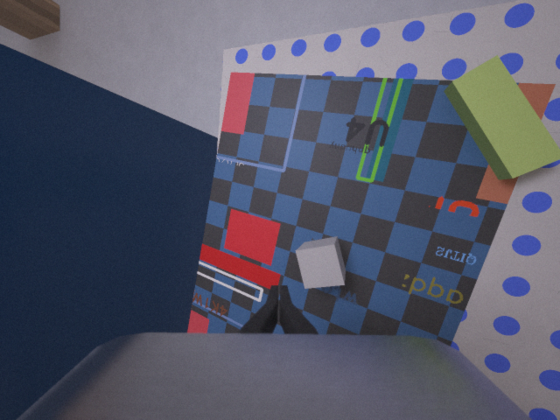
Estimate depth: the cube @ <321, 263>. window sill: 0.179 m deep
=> approx. 0.18 m
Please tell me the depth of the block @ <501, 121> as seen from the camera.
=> approx. 0.148 m
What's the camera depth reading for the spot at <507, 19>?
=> approx. 0.155 m
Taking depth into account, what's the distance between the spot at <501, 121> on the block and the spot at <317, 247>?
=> approx. 0.171 m
